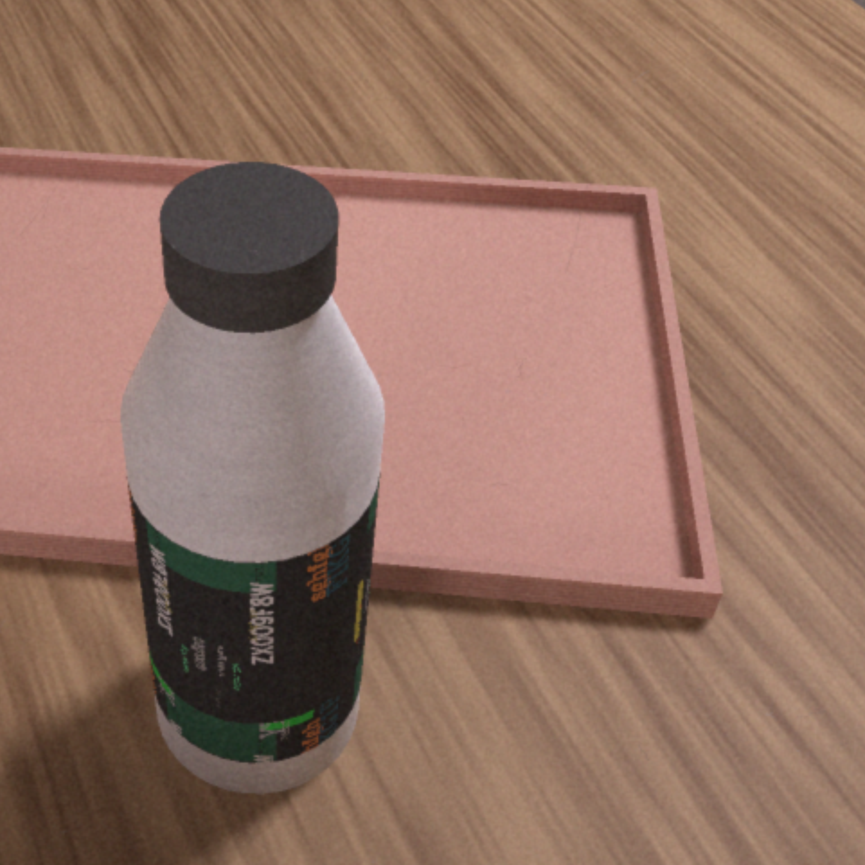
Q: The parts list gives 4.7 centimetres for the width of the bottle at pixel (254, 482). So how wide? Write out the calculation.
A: Physical size = 4.7 cm (from the question)
Answer: 4.7 cm
